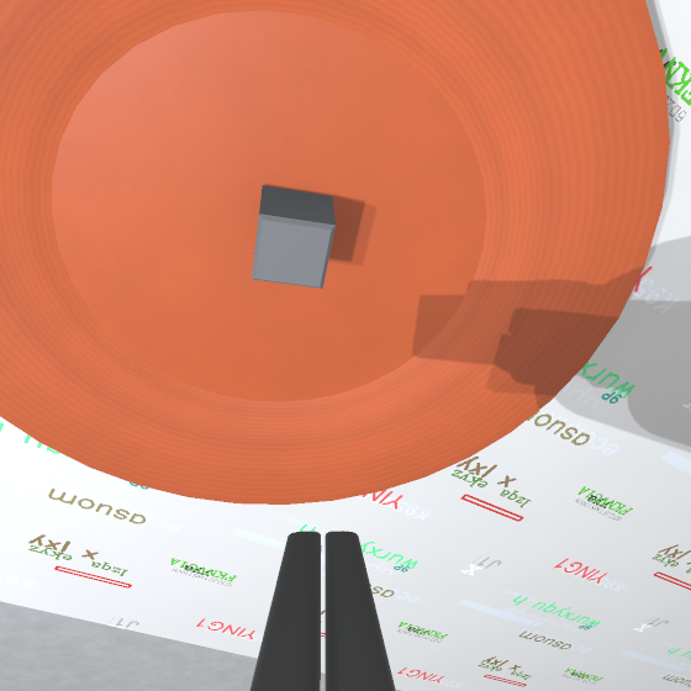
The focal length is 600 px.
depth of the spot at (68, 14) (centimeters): 15.4
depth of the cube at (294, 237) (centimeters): 17.9
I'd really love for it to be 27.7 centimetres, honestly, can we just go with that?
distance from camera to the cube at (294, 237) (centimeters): 17.9
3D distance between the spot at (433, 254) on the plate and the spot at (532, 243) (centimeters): 3.4
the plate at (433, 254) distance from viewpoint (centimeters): 21.2
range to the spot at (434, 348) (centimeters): 23.7
